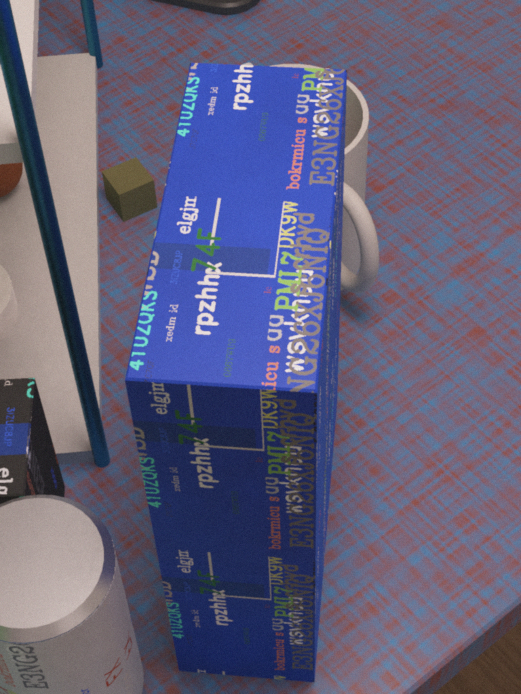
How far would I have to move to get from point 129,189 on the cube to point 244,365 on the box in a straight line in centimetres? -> I get 37 cm.
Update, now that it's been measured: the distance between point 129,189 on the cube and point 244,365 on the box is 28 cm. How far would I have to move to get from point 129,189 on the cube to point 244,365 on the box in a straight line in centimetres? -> Straight line: 28 cm.
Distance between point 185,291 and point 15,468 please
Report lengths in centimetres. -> Straight line: 12 cm.
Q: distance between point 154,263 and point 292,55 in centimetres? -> Straight line: 35 cm.
